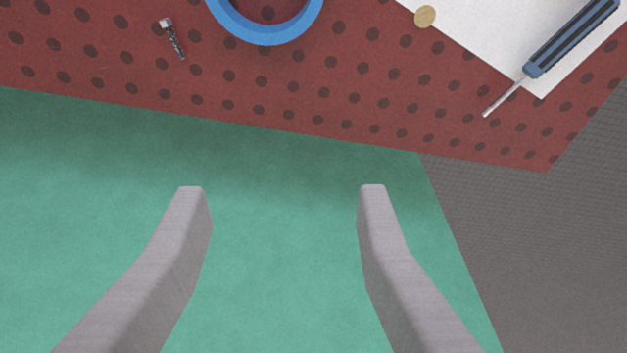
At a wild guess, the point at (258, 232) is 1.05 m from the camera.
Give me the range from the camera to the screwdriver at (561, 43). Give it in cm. approx. 28.2 centimetres
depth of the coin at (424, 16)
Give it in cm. approx. 28.1 centimetres
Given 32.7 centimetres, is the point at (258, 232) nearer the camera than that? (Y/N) N
